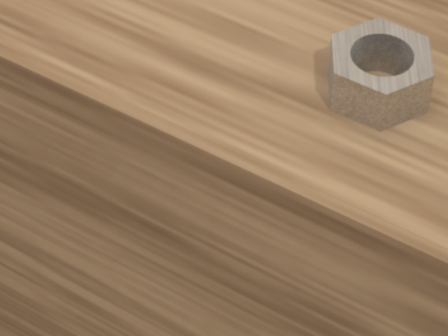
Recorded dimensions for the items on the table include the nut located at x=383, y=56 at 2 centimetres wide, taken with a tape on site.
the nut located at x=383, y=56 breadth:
2 centimetres
